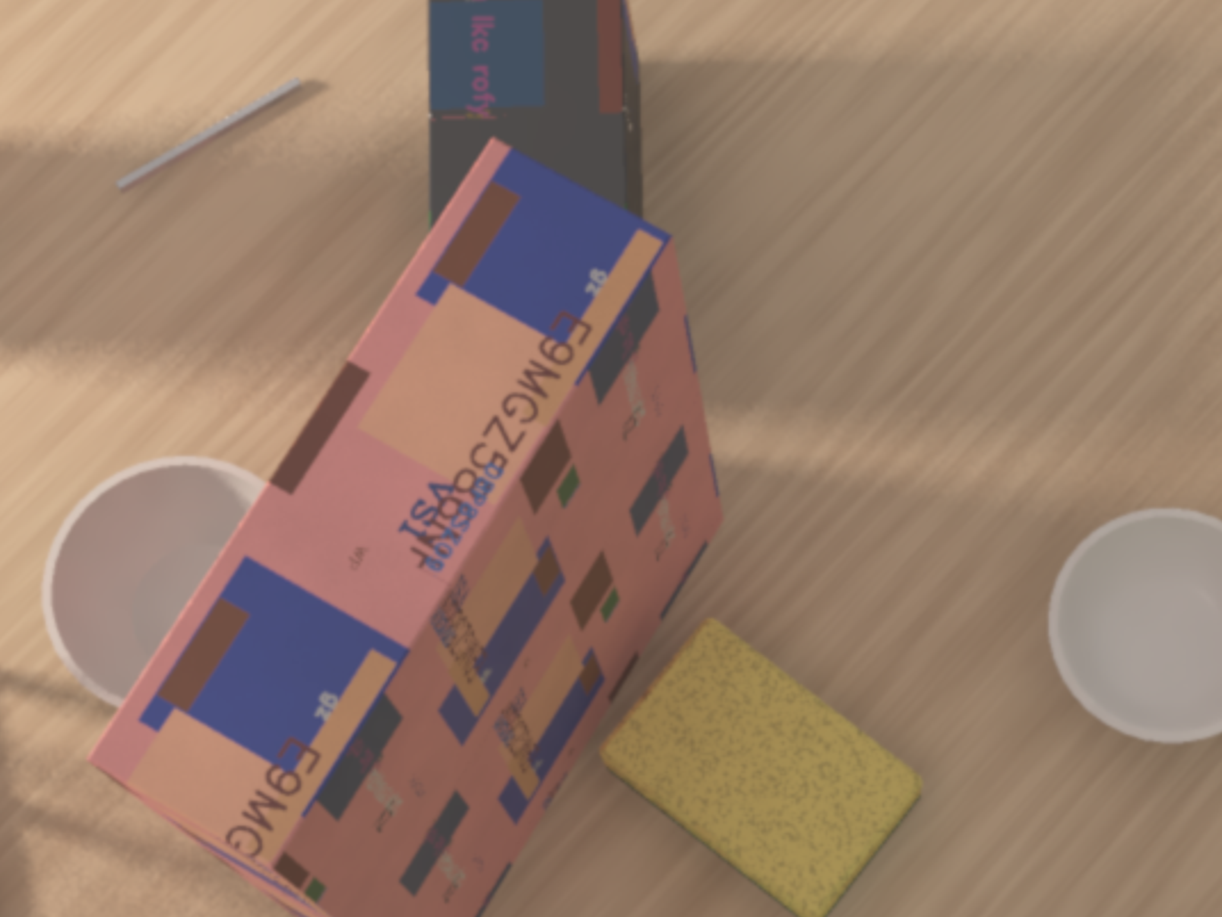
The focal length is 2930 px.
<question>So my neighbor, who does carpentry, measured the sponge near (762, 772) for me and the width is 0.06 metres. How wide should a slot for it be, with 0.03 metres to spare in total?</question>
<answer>0.09 metres</answer>
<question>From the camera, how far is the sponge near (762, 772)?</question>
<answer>0.96 metres</answer>
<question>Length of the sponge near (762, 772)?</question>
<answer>0.093 metres</answer>
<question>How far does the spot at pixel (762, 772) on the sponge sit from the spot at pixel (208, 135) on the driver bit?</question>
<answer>0.306 metres</answer>
